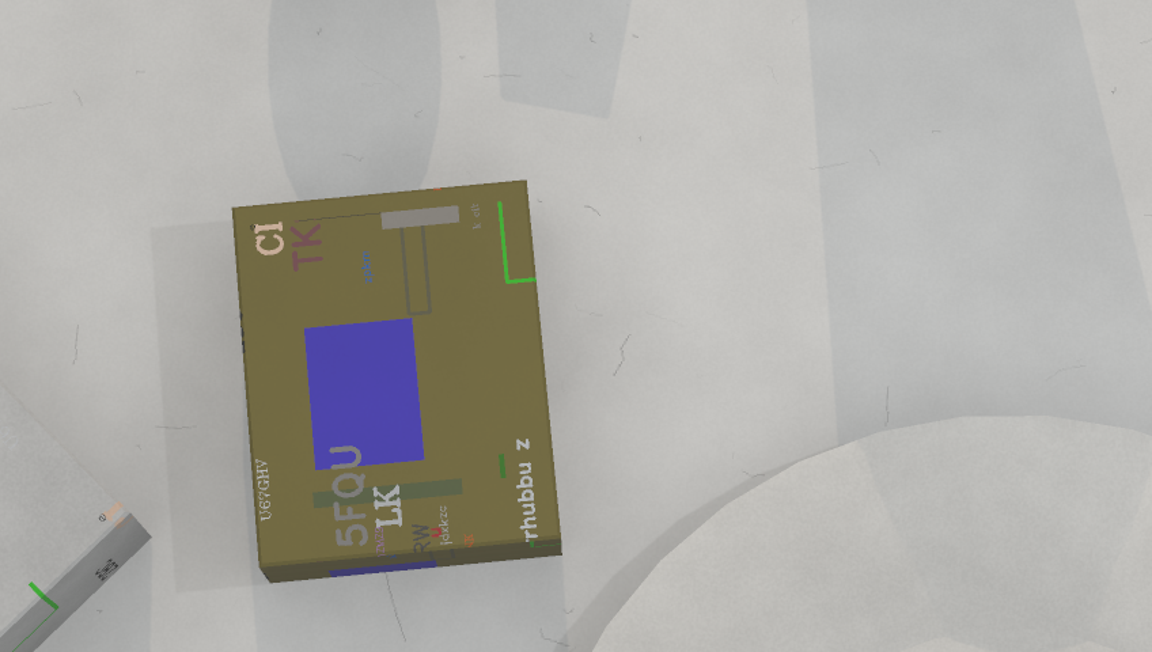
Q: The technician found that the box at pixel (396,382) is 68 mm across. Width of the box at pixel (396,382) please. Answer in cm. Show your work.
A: Real span = 6.8 cm (your figure)
No estimate is needed, so the answer is 6.8 cm.
